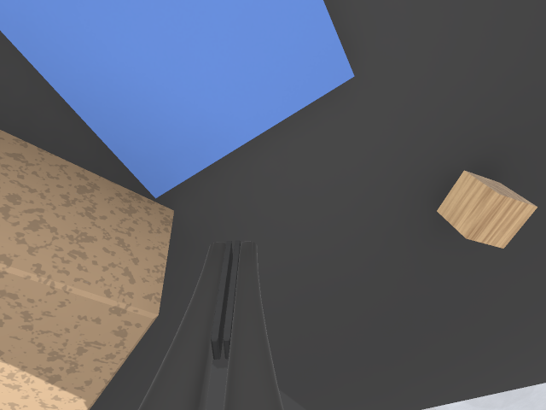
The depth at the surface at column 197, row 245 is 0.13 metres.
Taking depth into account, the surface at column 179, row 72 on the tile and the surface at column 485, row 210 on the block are 0.108 metres apart.
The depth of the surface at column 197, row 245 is 0.13 metres.
